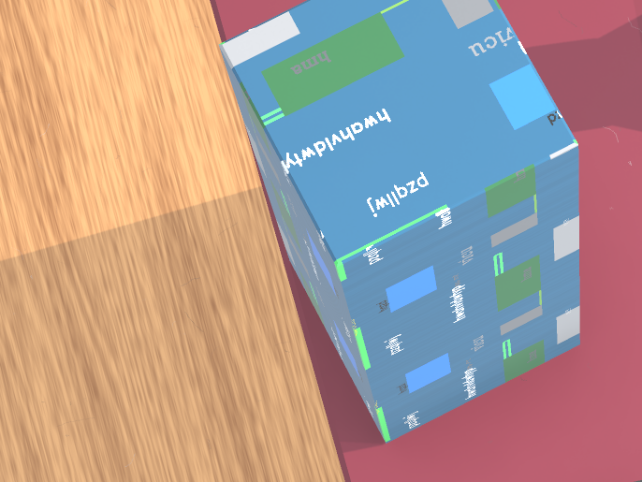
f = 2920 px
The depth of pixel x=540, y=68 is 100.8 centimetres.
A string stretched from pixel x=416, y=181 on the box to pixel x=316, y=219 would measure 2.9 centimetres.
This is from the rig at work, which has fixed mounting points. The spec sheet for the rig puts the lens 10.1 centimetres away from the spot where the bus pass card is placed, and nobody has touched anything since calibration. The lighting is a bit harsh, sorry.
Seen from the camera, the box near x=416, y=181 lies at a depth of 78.5 centimetres.
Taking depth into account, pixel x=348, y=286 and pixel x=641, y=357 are 20.1 centimetres apart.
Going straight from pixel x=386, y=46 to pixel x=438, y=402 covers 19.2 centimetres.
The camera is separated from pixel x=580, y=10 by 101.3 centimetres.
